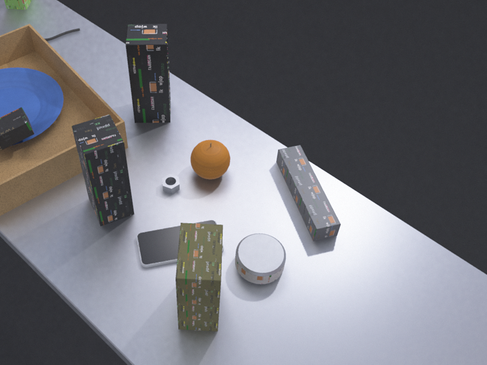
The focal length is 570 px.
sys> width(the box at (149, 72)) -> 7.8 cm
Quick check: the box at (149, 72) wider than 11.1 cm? no
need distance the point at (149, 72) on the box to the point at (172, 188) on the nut approximately 23.1 cm
